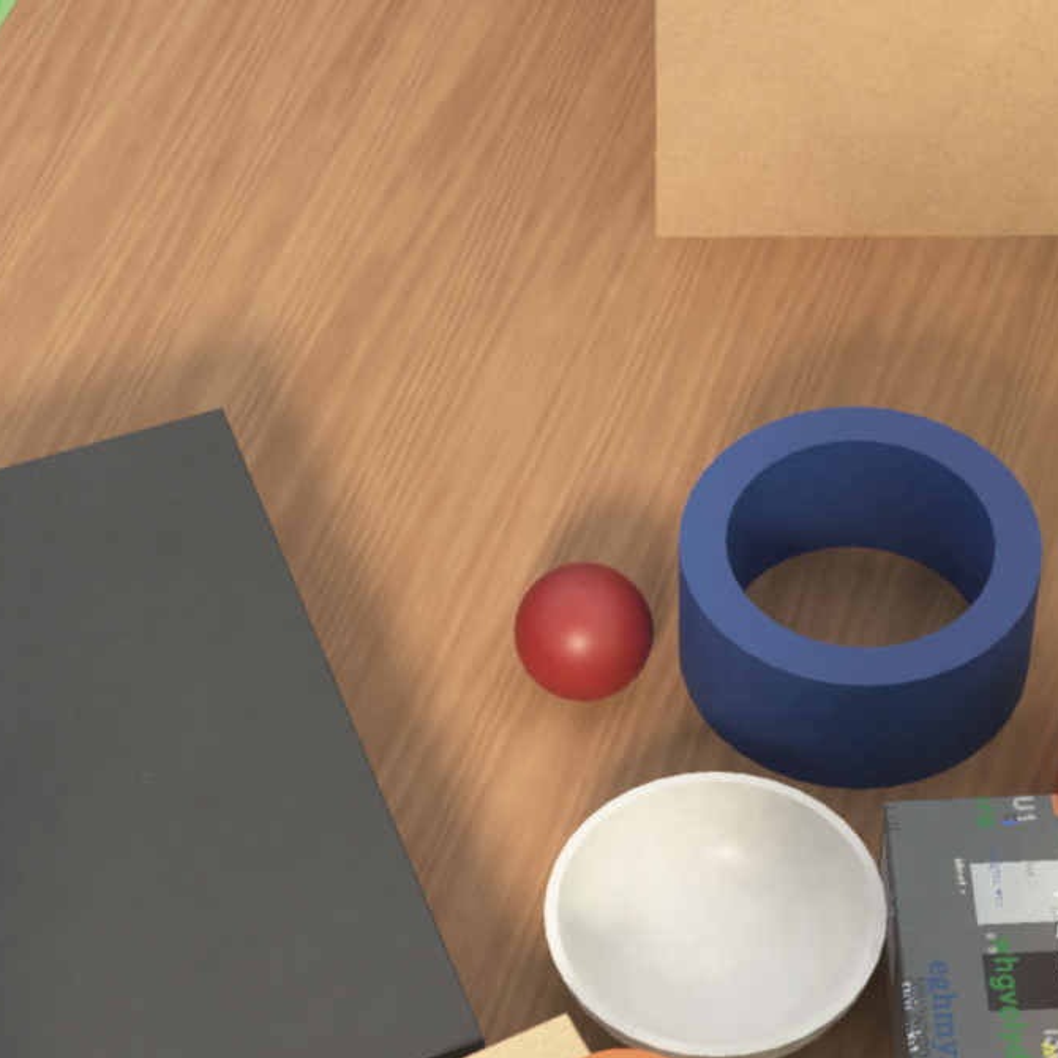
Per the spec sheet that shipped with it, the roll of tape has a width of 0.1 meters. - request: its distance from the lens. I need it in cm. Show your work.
Real size: about 10.0 cm (your figure)
Opposite edges: (678, 593), (1036, 602)
Size in the image = sqrt((1036 - 678)^2 + (602 - 593)^2) = 358 px
Focal length: about 3680 px
Depth = focal length * real size / size in the image = 3680 * 10.0 / 358 = 102.8 cm
